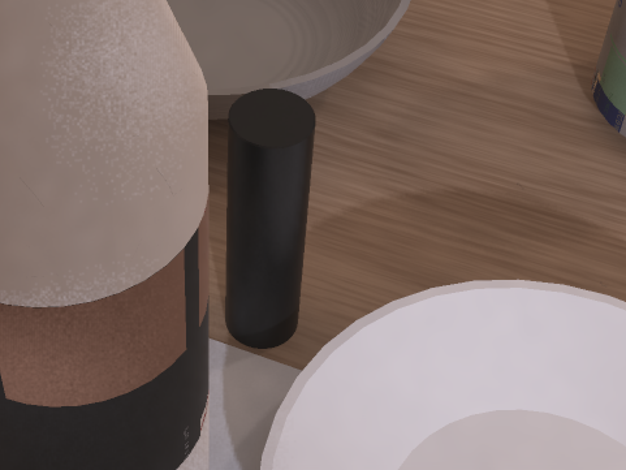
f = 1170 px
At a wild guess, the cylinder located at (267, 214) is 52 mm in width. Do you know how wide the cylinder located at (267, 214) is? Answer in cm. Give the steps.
Depth ~ 31.2 cm
Endpoints: (226, 217), (305, 219)
Size in the image = sqrt((305 - 226)**2 + (219 - 217)**2) = 79 px
Actual size = depth * size in the image / focal length = 31.2 * 79 / 1170 = 2.1 cm
